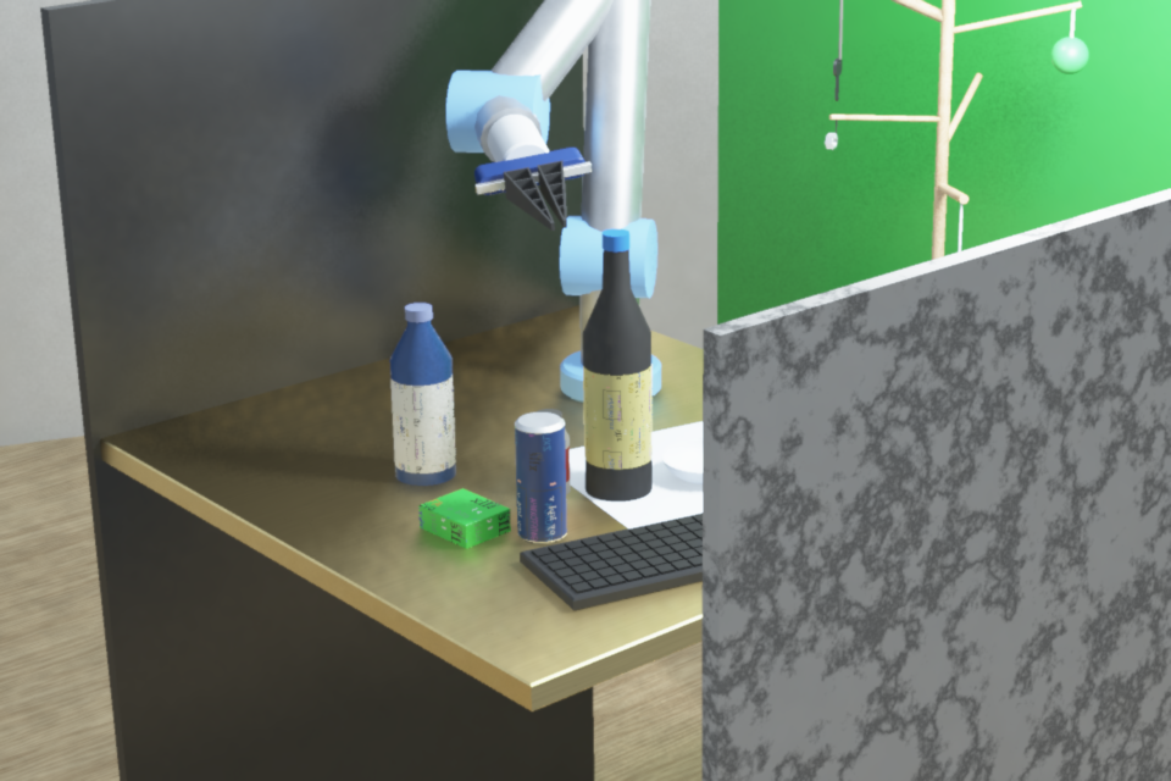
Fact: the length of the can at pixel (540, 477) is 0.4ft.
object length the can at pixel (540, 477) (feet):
0.4
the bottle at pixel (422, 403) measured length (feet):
0.6
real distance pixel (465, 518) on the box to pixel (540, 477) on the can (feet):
0.3
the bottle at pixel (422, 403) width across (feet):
0.2
